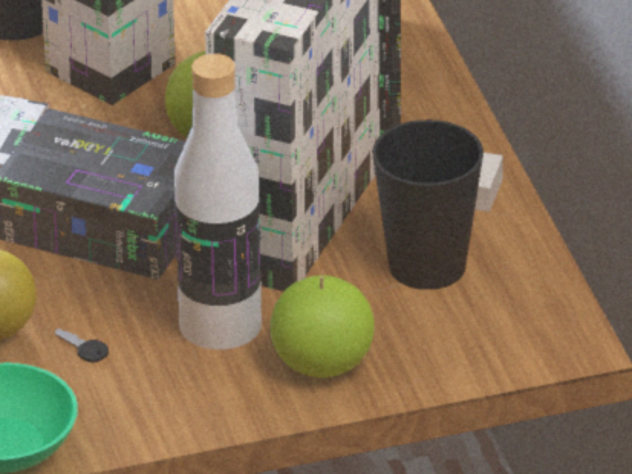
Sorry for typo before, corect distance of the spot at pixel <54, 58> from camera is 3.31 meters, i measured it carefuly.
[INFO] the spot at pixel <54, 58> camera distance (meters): 3.31
